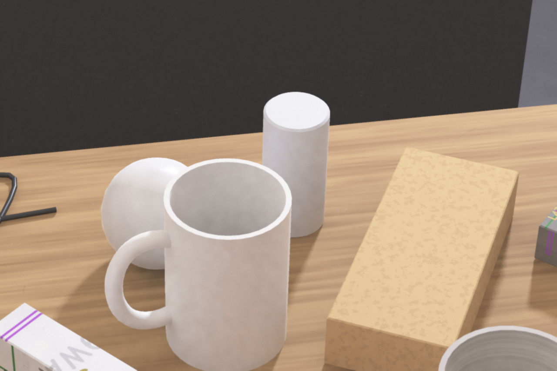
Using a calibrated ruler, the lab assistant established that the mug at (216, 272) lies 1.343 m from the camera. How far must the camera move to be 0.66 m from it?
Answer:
0.683 m
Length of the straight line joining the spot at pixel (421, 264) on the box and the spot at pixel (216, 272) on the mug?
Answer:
0.187 m
